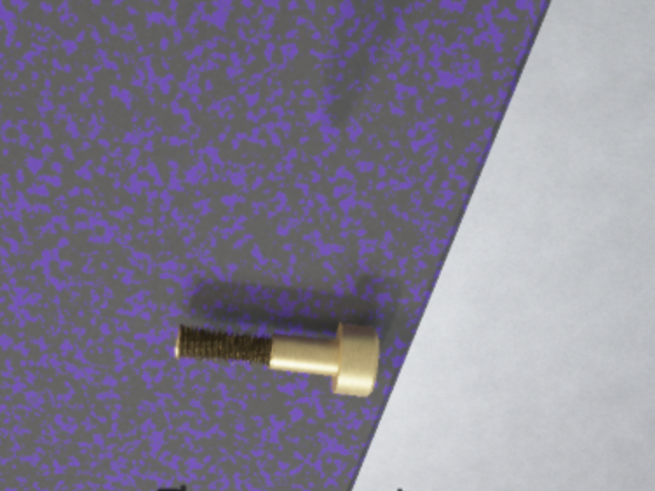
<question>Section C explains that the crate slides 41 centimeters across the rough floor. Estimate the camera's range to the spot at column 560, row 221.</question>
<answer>109.8 centimeters</answer>
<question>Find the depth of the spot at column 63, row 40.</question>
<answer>13.8 centimeters</answer>
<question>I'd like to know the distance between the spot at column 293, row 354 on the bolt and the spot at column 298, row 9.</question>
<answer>7 centimeters</answer>
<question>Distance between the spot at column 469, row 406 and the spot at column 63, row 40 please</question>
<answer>114.6 centimeters</answer>
